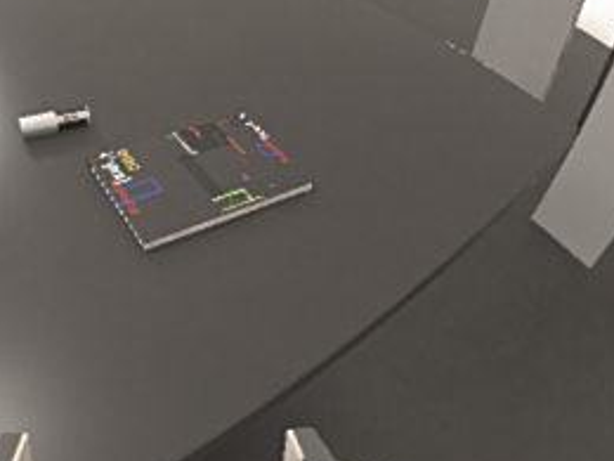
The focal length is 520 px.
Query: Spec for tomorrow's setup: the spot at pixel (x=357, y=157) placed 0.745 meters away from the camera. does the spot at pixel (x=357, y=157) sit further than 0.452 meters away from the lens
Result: Yes
